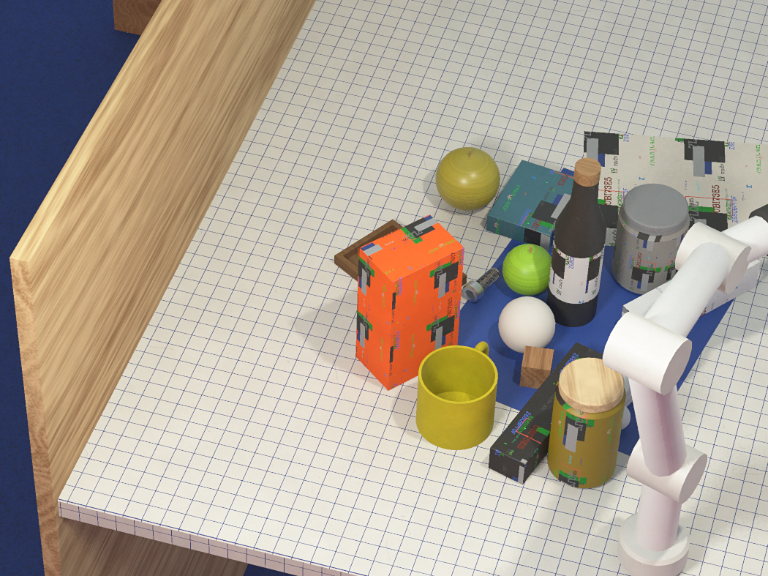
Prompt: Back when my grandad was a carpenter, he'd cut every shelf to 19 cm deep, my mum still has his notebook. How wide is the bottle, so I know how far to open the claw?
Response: 6 cm

